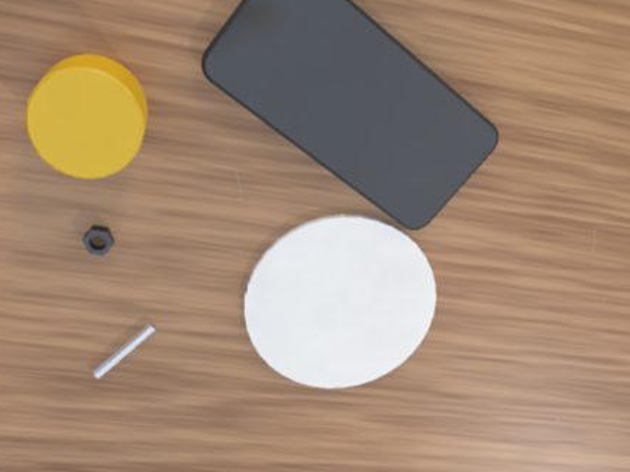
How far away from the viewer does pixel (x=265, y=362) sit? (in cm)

43.3

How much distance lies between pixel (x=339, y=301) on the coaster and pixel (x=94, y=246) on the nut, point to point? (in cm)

13

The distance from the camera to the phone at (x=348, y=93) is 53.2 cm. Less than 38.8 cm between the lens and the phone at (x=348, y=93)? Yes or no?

No.

